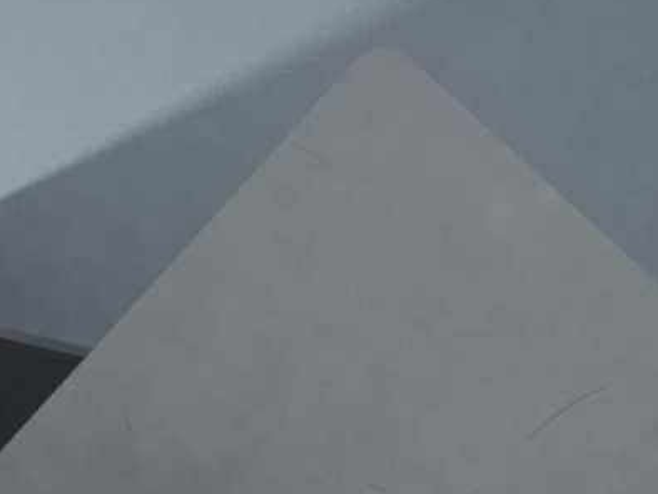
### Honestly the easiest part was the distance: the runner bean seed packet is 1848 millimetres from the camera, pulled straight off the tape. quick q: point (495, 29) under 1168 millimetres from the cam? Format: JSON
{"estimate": true}

